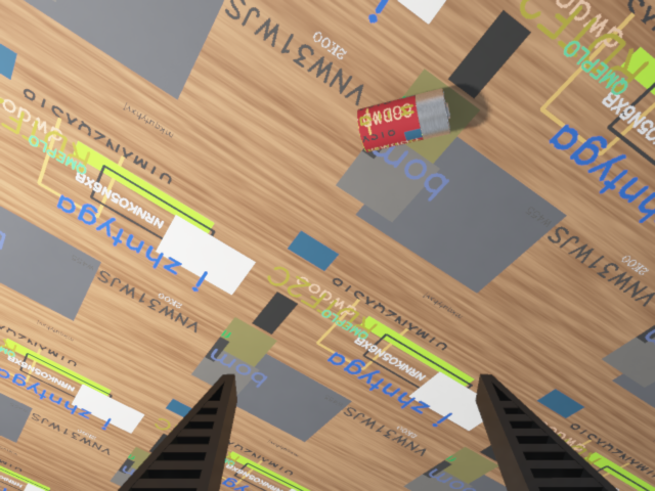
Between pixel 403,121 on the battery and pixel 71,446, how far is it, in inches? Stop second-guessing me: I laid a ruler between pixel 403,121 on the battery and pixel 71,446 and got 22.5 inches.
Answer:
22.5 inches
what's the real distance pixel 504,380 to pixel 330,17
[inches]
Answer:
13 inches
